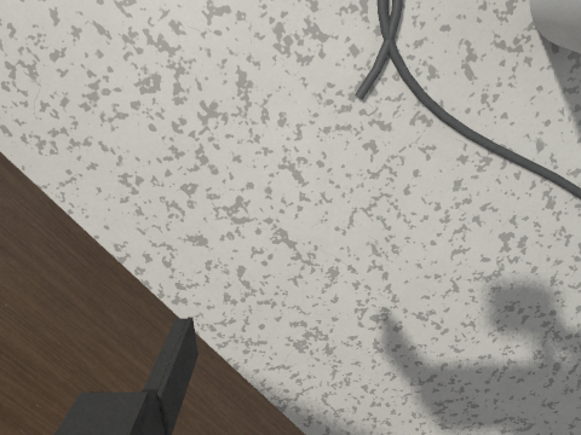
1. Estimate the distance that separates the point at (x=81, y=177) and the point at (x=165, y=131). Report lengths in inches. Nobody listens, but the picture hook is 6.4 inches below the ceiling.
2.4
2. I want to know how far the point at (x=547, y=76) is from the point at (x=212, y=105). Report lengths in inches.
7.4
